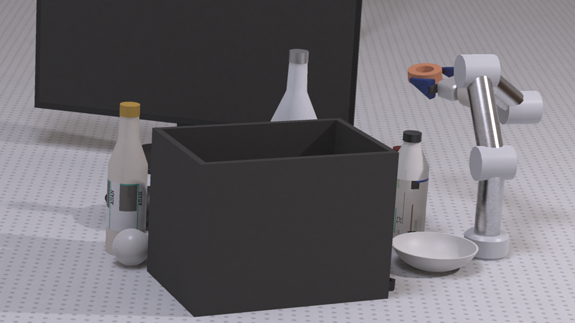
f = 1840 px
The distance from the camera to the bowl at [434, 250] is 2.9 meters.
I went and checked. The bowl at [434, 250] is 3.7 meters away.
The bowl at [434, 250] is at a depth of 3.7 meters.
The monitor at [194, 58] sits 4.2 meters from the camera.
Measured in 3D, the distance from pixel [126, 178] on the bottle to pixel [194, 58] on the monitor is 0.7 meters.
